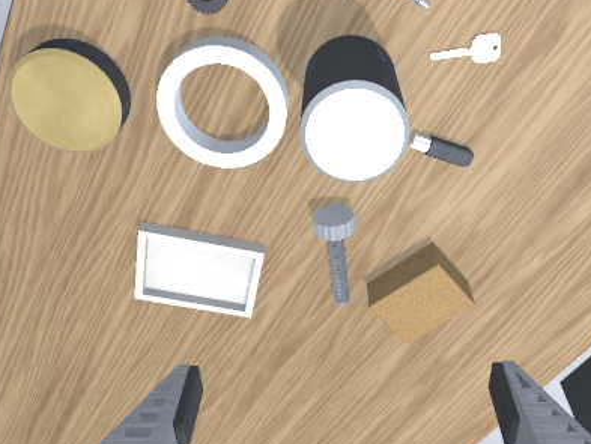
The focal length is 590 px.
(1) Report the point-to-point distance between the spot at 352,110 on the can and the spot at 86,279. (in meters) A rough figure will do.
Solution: 0.36
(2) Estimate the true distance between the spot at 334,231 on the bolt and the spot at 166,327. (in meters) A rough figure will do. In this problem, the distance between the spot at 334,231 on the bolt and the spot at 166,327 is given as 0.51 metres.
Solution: 0.51
